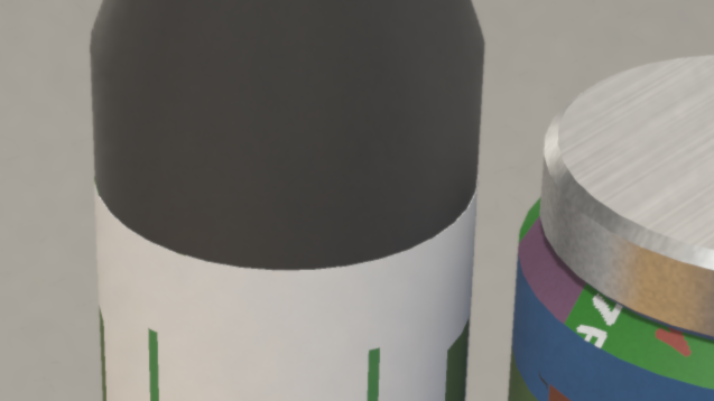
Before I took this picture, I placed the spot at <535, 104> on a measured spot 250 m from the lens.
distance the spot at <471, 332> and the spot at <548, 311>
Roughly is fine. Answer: 173 centimeters.
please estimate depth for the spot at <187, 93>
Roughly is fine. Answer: 31 centimeters.
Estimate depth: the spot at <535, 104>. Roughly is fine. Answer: I think there's been a mix-up: it looks like 247 centimeters, not 250 m.
